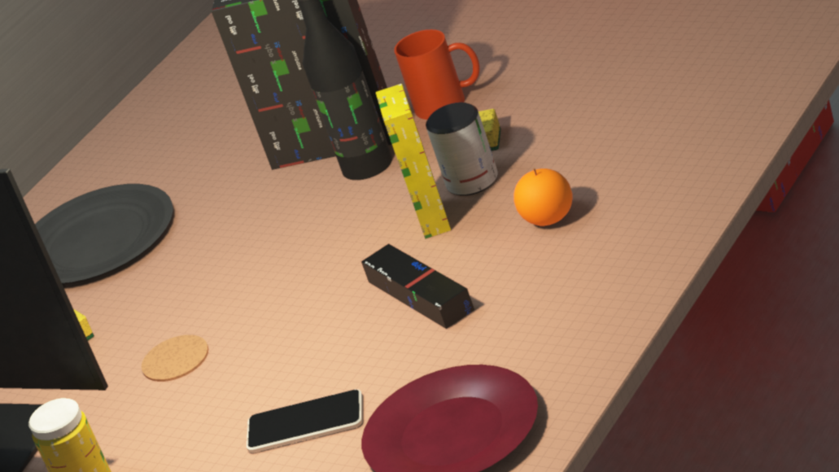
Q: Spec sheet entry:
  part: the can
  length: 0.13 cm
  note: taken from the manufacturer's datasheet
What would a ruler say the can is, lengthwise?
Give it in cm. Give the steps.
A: 0.13 cm can't be right, so I'll go by the picture.
Distance from the camera ≈ 310.7 cm
Endpoints: (447, 105), (476, 193)
Size in pixels = sqrt((476 - 447)^2 + (193 - 105)^2) = 93 px
Focal length ≈ 2280 px
Real size = distance from the camera * size in pixels / focal length = 310.7 * 93 / 2280 = 12.7 cm
